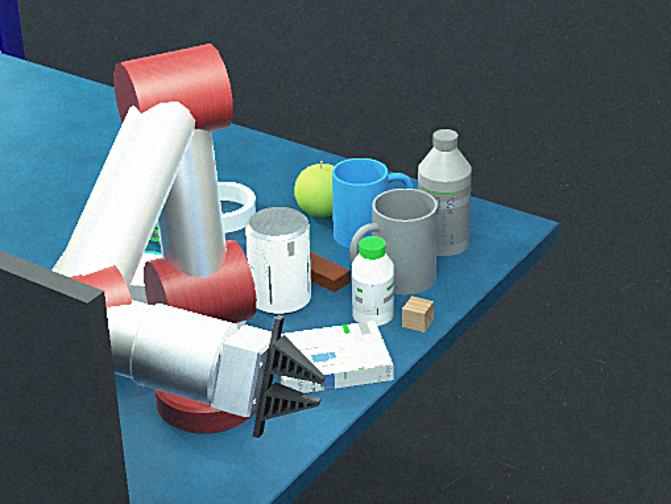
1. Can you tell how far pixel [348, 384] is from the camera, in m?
approx. 1.7 meters
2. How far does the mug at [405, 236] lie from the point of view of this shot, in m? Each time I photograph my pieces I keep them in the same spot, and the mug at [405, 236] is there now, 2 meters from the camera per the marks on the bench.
2 meters
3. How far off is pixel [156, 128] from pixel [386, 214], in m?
approx. 0.5 meters
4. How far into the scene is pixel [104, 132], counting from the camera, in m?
approx. 2.5 meters
